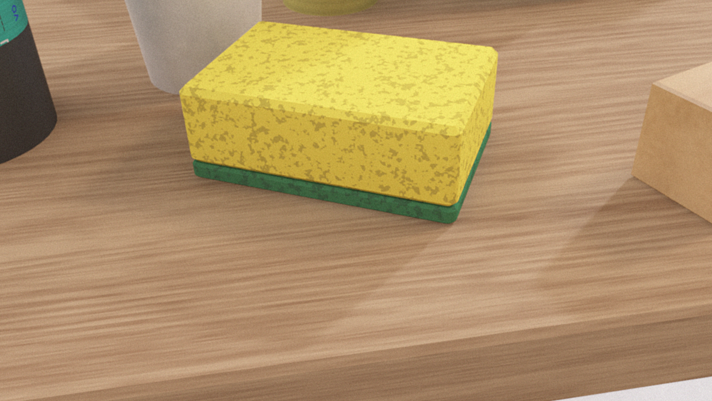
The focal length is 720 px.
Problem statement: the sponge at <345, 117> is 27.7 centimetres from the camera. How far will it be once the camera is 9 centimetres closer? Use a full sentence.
That comes to 18.7 centimetres.
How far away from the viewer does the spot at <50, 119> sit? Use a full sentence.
Measured from the camera, the spot at <50, 119> is 35.8 centimetres away.
